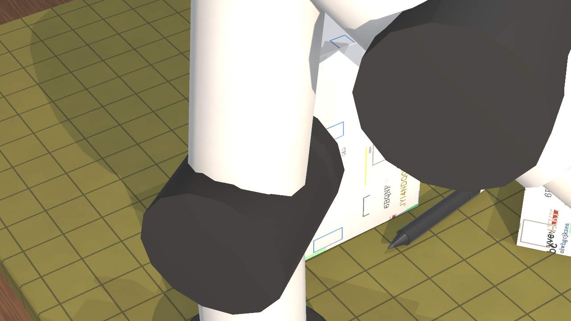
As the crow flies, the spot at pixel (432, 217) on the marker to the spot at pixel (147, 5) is 514 mm.
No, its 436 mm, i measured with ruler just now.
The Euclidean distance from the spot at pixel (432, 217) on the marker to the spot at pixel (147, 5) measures 436 mm.
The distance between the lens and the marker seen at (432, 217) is 850 mm.
